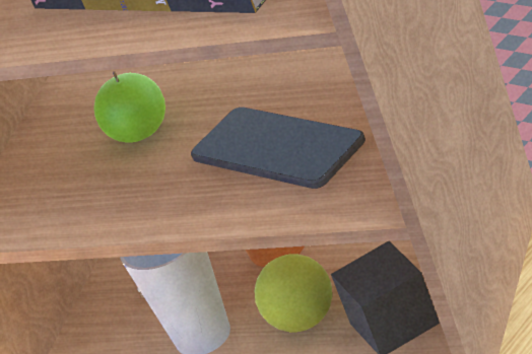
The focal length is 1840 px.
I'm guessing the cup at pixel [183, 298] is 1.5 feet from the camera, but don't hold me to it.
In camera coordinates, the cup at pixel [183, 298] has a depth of 5.1 feet.
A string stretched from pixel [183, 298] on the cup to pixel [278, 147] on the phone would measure 0.6 feet.
